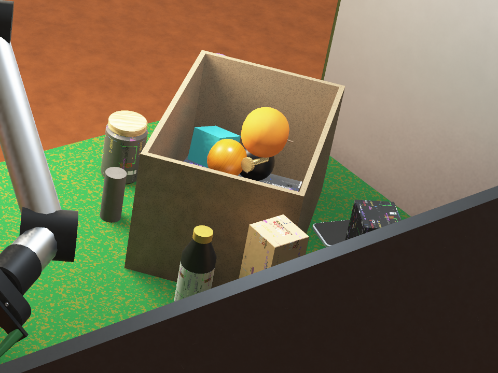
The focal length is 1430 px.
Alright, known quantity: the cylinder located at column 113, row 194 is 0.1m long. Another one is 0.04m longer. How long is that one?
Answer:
0.14m
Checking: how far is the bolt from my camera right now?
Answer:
around 2.42m
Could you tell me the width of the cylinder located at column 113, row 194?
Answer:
around 0.04m
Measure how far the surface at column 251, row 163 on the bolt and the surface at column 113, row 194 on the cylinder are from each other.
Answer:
around 0.25m
